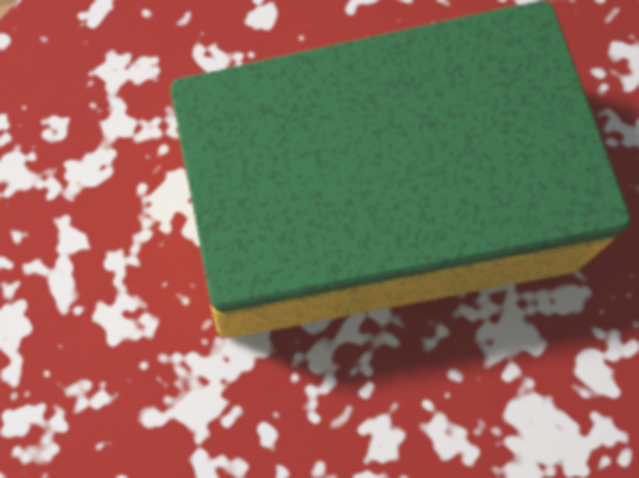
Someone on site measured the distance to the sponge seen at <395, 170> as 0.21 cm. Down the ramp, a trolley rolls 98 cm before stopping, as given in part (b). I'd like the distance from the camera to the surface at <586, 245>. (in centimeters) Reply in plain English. Roughly 20.3 cm.
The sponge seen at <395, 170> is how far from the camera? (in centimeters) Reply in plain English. 0.21 cm can't be right. It looks like about 19.9 cm.
